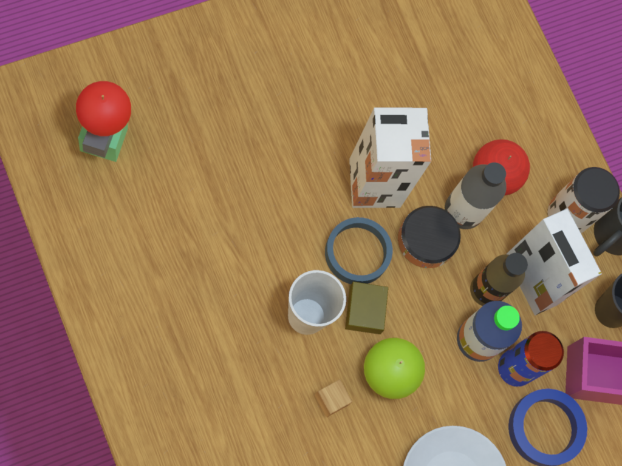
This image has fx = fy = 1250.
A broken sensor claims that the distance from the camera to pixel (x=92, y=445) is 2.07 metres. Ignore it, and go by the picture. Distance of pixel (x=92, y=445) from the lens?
2.34 metres.

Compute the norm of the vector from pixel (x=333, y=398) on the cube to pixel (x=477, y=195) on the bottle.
0.33 metres.

